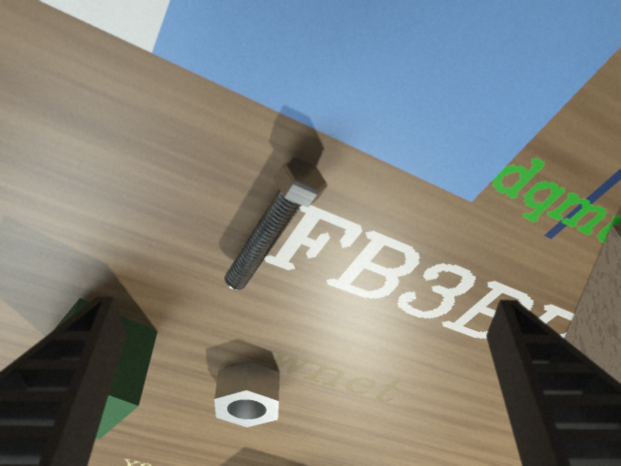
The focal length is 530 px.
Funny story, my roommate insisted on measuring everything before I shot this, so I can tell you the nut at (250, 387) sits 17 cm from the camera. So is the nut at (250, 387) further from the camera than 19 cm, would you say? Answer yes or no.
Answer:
no
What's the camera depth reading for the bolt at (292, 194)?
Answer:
12 cm
